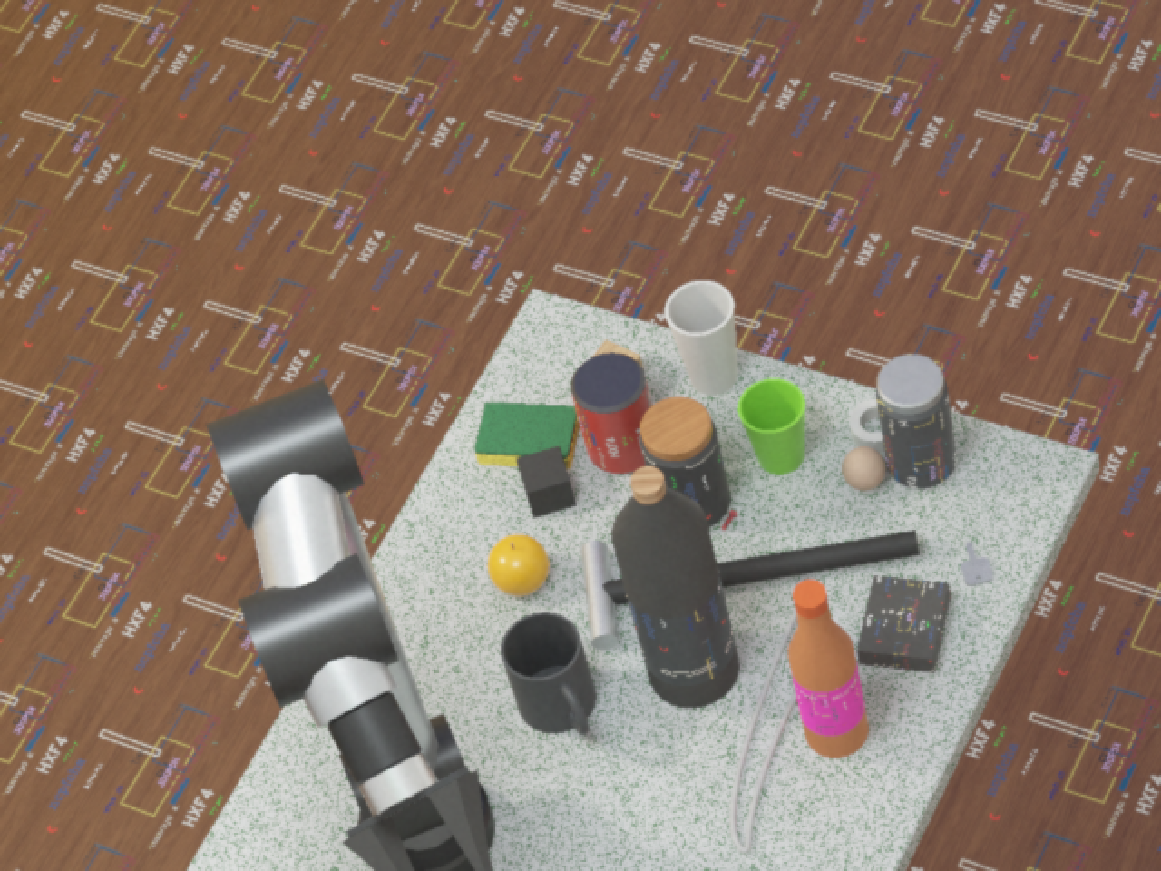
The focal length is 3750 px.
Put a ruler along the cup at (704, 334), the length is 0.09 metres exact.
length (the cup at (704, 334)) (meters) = 0.09
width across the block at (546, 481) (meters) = 0.03
